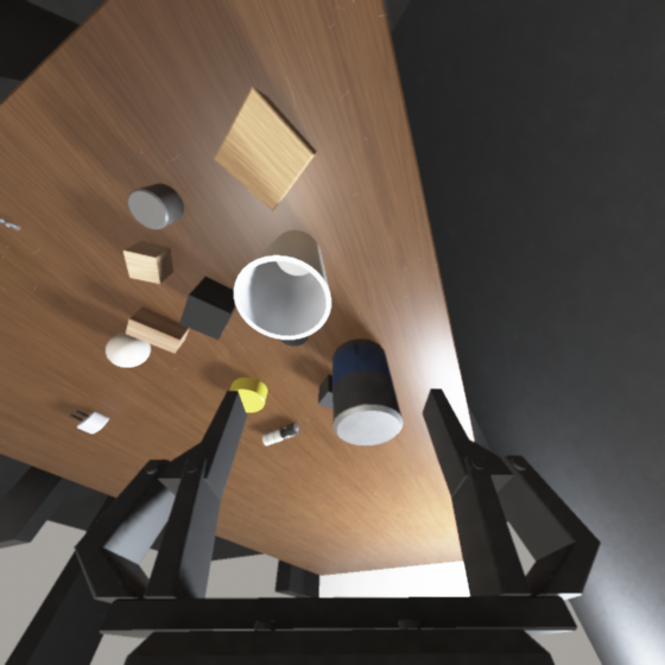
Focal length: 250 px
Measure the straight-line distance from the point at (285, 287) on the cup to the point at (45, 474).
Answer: Roughly 221.9 centimetres
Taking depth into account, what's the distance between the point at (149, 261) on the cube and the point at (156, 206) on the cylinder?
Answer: Roughly 5.7 centimetres
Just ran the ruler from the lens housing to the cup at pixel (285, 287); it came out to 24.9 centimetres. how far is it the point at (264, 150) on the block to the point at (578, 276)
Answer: Roughly 42.1 centimetres
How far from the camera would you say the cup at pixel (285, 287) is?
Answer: 24.9 centimetres
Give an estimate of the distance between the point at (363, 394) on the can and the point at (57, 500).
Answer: Roughly 200 centimetres
